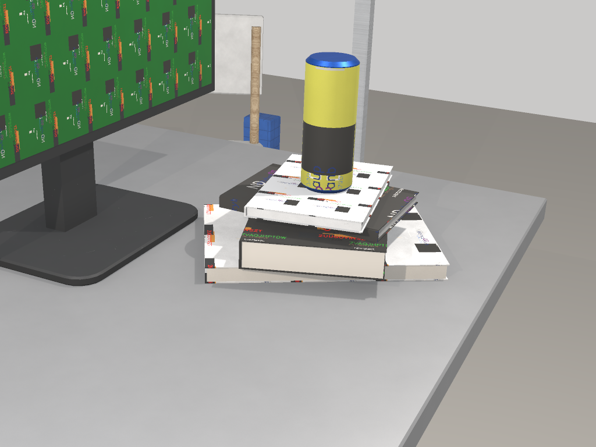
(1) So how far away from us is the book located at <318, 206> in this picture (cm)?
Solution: approx. 86 cm
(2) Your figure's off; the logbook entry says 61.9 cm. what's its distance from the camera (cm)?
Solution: 61.9 cm
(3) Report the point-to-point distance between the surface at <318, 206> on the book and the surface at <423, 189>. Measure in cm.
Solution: approx. 21.4 cm
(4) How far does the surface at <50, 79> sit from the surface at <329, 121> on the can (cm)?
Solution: approx. 19.5 cm
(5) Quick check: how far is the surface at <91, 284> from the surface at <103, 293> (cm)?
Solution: approx. 1.7 cm
